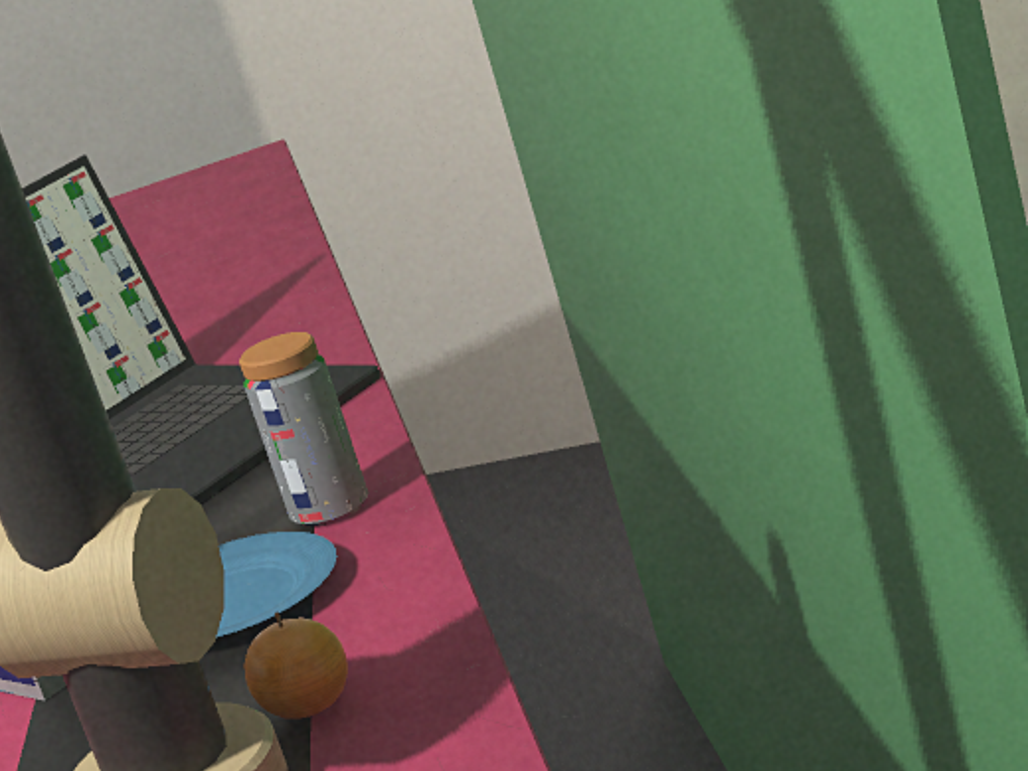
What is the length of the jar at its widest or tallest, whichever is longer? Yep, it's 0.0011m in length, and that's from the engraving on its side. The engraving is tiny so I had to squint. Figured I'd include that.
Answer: About 0.14m, going by the photo. Is 0.0011m a typo?
